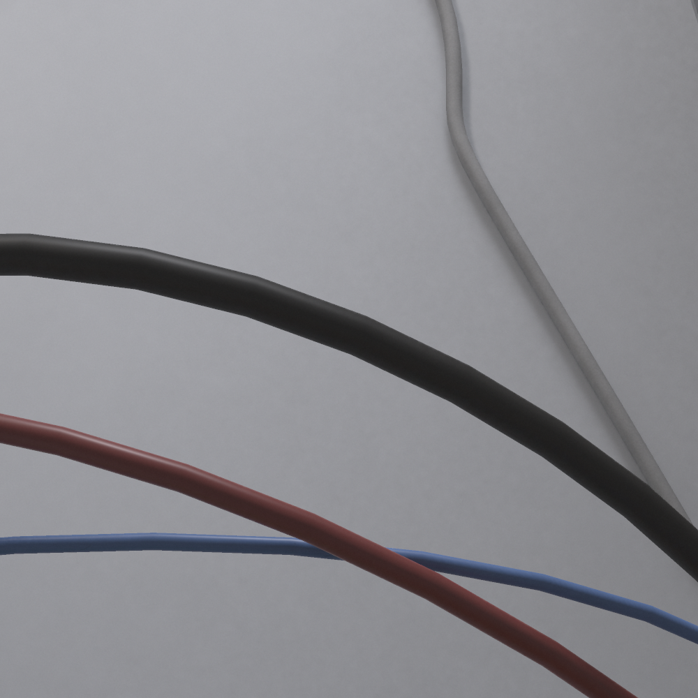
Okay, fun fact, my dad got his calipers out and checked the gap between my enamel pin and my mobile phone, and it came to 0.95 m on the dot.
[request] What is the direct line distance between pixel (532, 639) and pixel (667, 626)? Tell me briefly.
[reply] ~0.033 m
